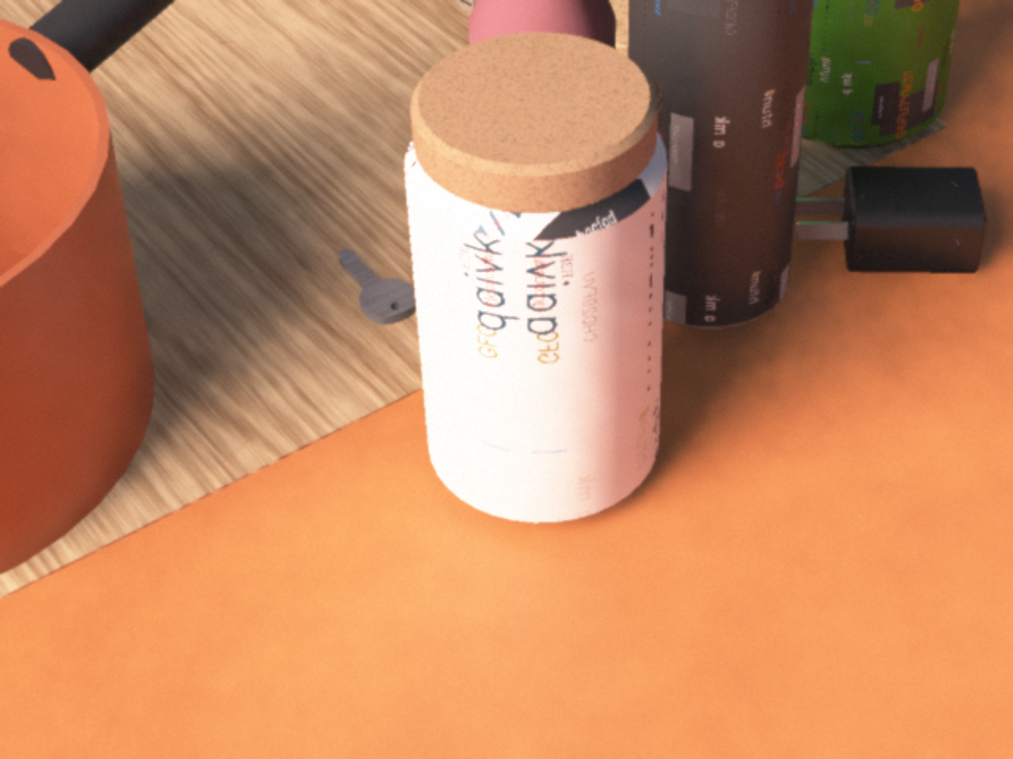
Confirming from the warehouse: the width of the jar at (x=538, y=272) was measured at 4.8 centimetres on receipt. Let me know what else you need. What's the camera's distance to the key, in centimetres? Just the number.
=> 45.2
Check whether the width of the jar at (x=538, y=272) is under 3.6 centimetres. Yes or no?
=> no
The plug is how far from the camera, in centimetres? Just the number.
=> 44.4
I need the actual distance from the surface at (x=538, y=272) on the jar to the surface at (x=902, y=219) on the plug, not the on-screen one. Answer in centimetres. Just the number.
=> 13
